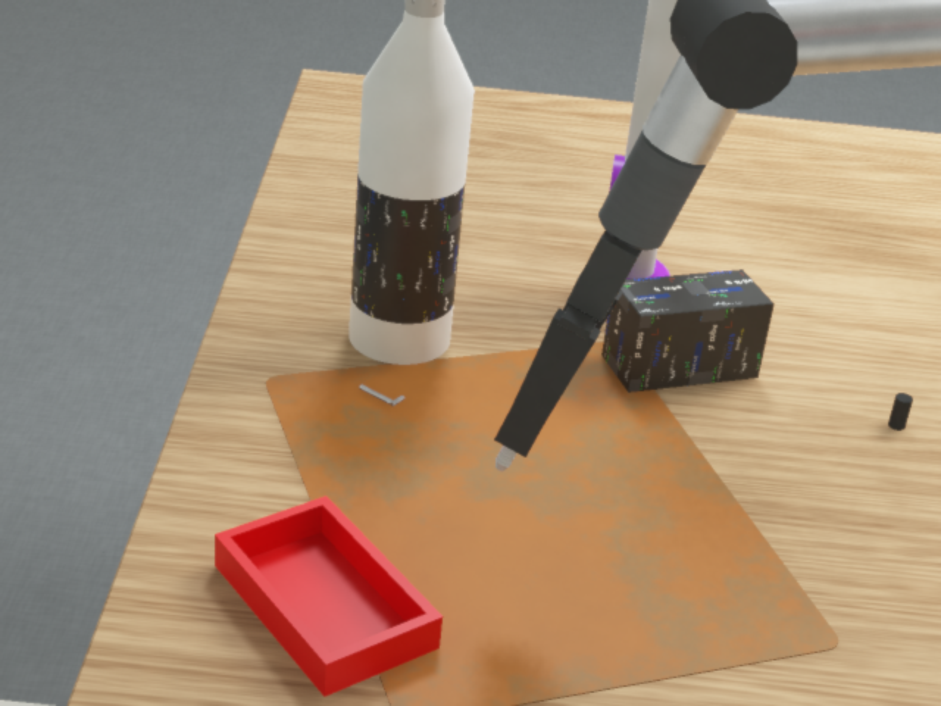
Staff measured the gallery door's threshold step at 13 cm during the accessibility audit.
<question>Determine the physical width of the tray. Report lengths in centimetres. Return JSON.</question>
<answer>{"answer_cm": 9.4}</answer>
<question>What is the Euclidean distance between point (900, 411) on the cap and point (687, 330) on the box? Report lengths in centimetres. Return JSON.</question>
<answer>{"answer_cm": 18.8}</answer>
